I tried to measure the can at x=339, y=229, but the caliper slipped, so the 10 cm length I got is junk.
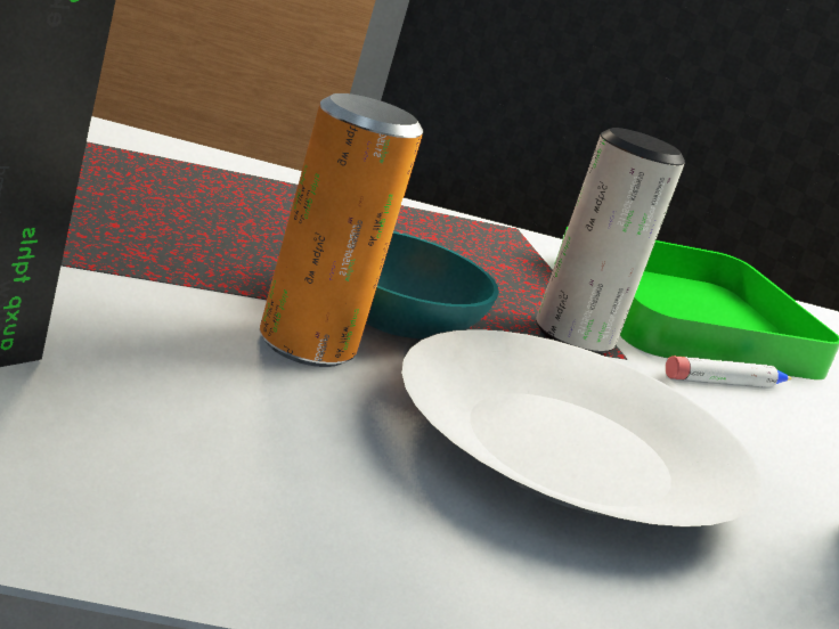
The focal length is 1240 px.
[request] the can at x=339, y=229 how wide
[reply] About 5 cm across.
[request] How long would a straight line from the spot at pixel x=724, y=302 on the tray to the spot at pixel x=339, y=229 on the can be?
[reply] They're about 44 cm apart.
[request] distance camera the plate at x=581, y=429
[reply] Estimated at 66 cm.
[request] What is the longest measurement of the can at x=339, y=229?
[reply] I'd say 14 cm.
